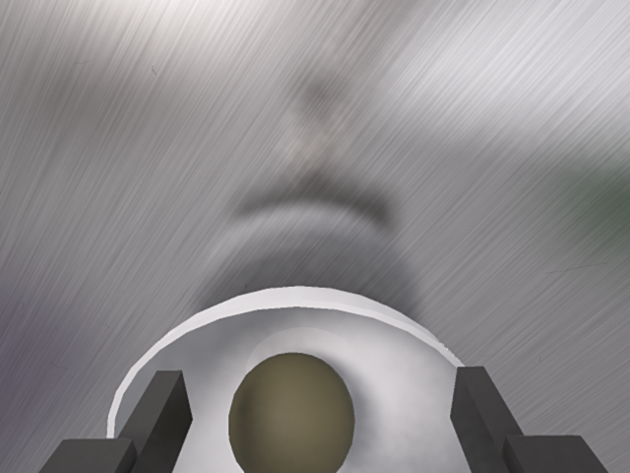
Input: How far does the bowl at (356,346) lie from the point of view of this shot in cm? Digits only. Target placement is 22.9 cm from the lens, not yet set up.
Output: 21.3
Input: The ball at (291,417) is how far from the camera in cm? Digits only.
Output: 16
